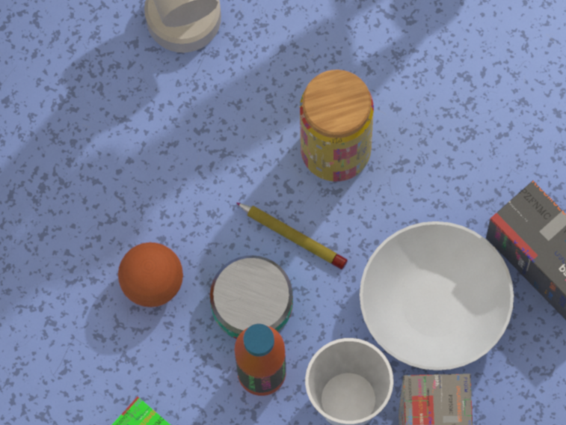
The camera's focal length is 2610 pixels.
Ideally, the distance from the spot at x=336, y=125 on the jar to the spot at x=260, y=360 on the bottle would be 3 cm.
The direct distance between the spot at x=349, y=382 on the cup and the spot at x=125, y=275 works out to 25 cm.
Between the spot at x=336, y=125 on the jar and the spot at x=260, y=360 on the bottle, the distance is 25 cm.
